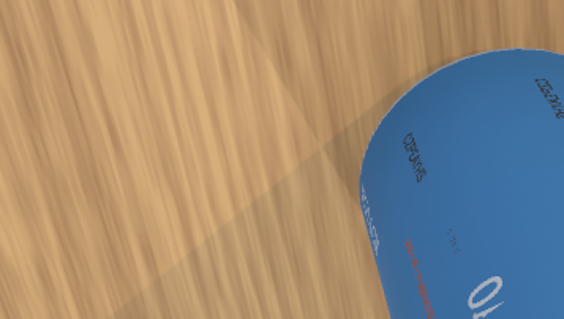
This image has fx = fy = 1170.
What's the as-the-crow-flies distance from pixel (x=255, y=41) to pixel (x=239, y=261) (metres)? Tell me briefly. Around 0.059 m.
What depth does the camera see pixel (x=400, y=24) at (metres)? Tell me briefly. About 0.254 m.
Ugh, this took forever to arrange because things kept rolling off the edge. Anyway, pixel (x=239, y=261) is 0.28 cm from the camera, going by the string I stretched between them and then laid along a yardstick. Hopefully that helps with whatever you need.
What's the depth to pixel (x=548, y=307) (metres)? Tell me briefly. That's 0.184 m.
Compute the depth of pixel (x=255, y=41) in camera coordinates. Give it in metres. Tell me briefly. The camera is 0.253 m from pixel (x=255, y=41).
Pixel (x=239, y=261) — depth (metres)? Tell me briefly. About 0.283 m, going by the photo. Is 0.28 cm a typo?
